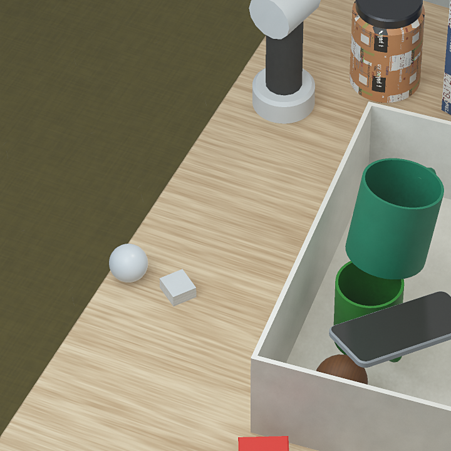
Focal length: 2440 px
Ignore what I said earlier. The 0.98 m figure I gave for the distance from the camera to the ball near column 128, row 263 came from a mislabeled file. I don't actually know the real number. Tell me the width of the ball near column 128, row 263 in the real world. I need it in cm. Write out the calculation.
Depth ≈ 267.2 cm
Edge pixels: (109, 263), (147, 263)
Size in the image = 147 - 109 = 38 px
Actual size = depth × size in the image / focal length = 267.2 × 38 / 2440 = 4.2 cm
